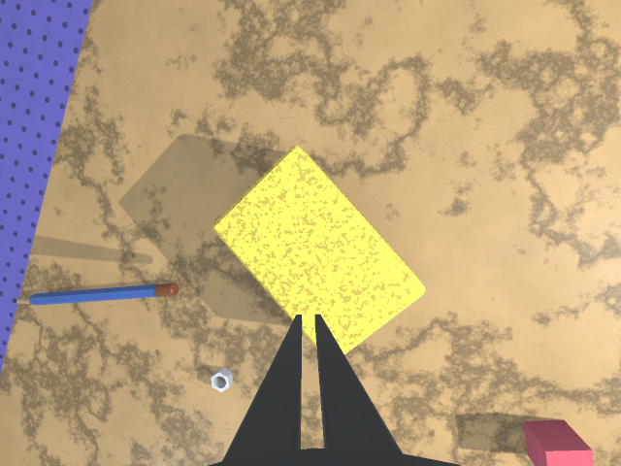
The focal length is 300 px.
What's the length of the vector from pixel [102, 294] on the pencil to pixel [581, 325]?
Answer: approximately 31 cm
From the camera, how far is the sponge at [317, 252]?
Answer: approximately 15.4 cm
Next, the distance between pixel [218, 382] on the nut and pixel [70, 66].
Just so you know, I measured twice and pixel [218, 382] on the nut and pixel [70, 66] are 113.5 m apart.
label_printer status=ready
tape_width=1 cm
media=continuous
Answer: It looks closer to 113.5 cm, so I'd double-check that 113.5 m.
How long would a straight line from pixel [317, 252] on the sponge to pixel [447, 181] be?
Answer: approximately 9.1 cm
